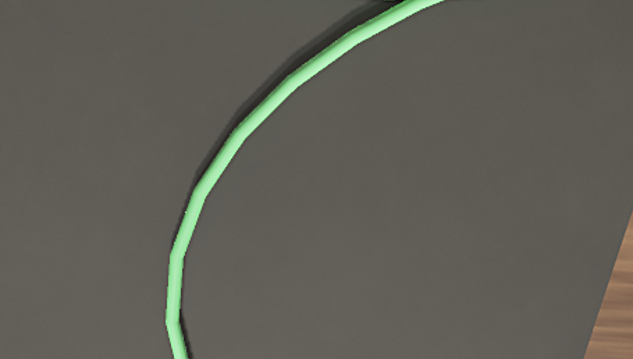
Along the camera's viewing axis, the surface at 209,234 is 25 cm out.
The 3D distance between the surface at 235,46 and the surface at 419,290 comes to 9 cm.
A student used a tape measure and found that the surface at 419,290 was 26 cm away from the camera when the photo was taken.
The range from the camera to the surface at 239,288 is 26 cm.
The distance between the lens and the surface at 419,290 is 26 cm.
